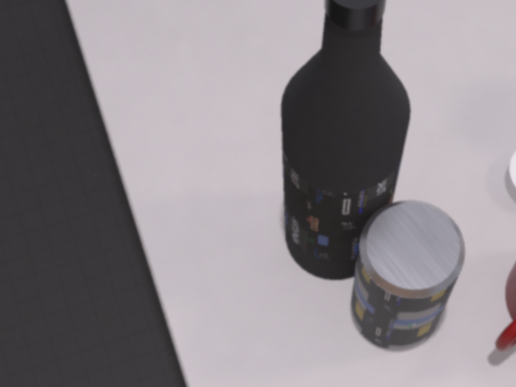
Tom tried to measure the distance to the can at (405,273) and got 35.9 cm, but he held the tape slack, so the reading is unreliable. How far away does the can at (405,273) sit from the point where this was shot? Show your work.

Physical span ≈ 6.1 cm
Endpoints: (357, 259), (451, 290)
Span in the image = √((451 - 357)² + (290 - 259)²) = 99 px
Focal length ≈ 950 px
Depth = focal length × physical span / span in the image = 950 × 6.1 / 99 = 58.5 cm
